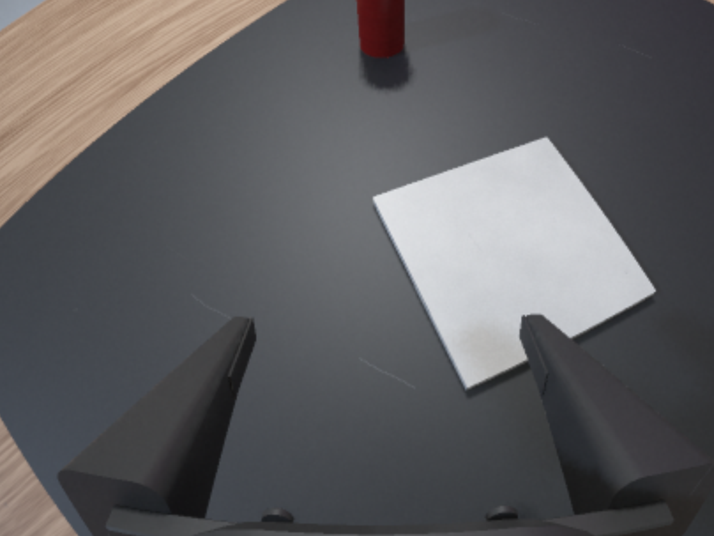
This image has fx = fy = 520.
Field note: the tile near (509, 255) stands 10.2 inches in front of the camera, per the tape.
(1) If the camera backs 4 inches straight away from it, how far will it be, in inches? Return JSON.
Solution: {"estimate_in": 14.2}
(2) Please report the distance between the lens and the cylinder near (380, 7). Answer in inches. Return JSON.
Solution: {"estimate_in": 12}
